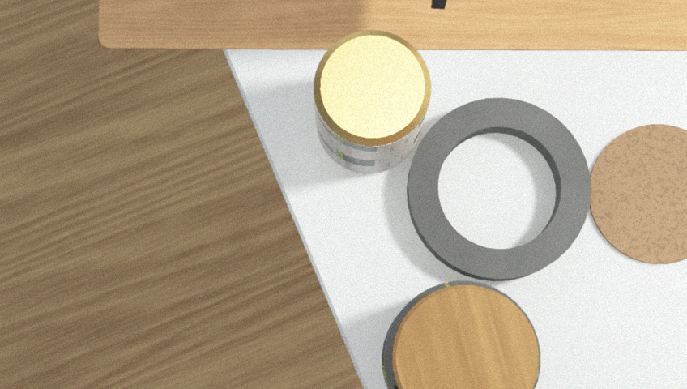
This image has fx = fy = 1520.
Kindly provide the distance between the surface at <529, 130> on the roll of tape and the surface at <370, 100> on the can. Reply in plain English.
About 14 centimeters apart.

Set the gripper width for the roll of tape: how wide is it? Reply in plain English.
11.4 centimeters

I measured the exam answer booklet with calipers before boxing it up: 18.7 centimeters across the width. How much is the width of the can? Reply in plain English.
The can: about 6.4 centimeters.

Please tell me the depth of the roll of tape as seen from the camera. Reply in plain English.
Depth: 94.3 centimeters.

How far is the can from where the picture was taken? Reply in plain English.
Roughly 84.5 centimeters from the viewpoint.

